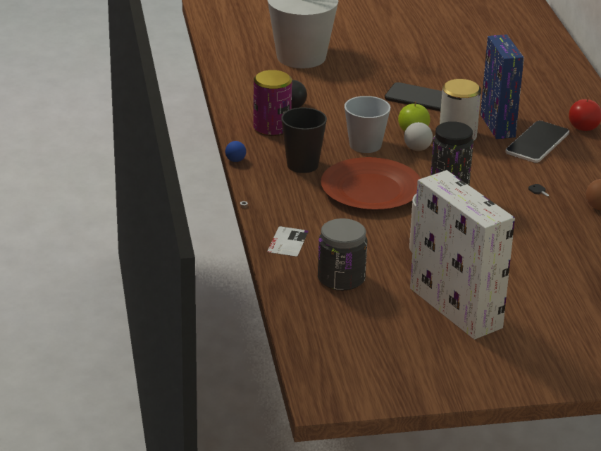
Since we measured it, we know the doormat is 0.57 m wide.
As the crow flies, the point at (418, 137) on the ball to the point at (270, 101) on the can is 0.29 m.
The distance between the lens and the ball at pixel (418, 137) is 3.14 m.
